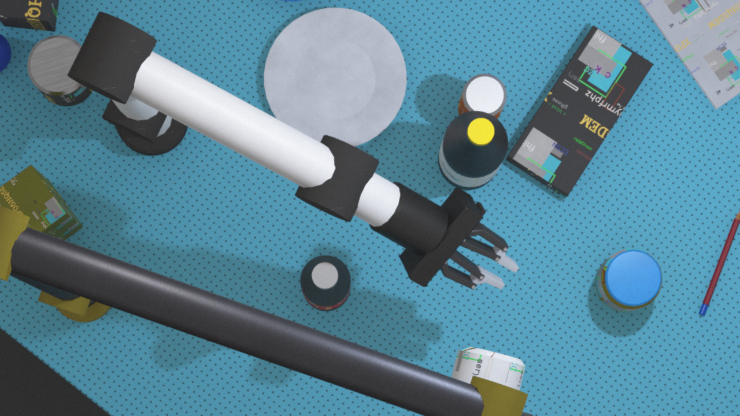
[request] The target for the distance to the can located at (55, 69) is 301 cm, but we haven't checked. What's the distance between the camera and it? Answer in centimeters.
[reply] Approx. 312 cm.
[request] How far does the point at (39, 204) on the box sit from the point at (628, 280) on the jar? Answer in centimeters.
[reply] Approx. 71 cm.
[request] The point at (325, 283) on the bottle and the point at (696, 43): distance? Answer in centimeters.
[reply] Approx. 60 cm.
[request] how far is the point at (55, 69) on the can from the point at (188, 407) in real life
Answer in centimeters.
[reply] Approx. 45 cm.
